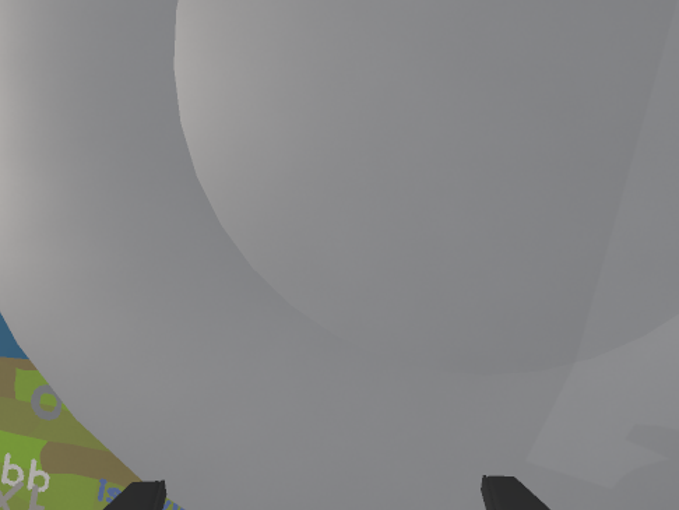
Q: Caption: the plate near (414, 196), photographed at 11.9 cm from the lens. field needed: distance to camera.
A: 11.9 cm
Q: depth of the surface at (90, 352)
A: approximately 11.9 cm
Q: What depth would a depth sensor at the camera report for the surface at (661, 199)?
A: approximately 11.7 cm
